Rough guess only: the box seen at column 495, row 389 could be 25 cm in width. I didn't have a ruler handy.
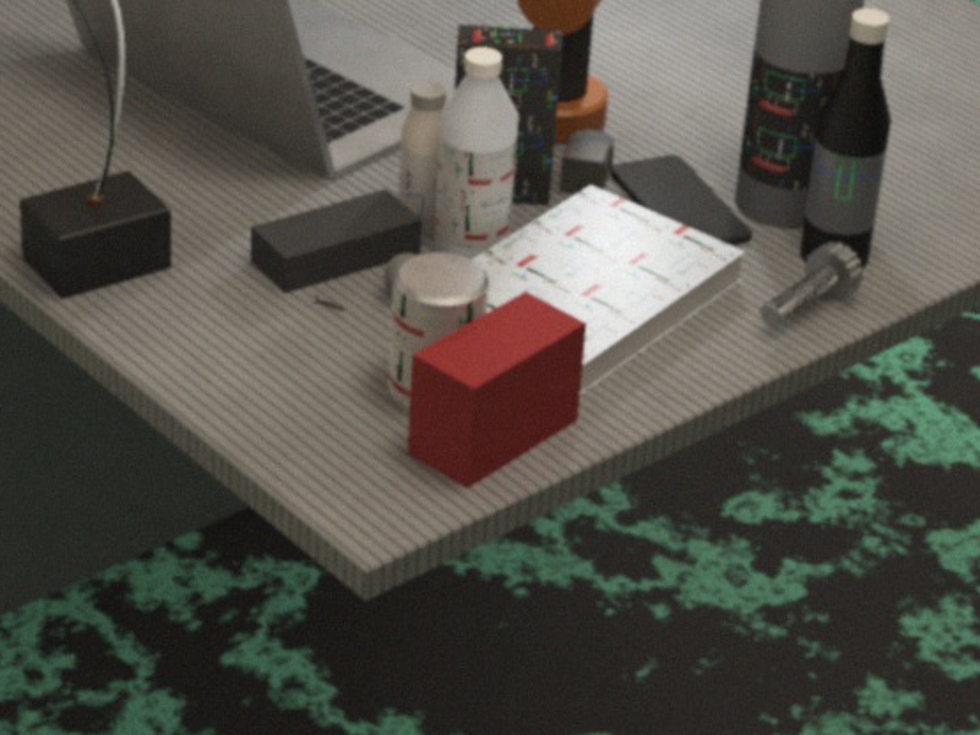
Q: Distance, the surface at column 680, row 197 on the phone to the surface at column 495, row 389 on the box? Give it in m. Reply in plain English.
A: Close to 0.46 meters.
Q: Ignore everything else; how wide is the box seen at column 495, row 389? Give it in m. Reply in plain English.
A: About 0.11 meters across.
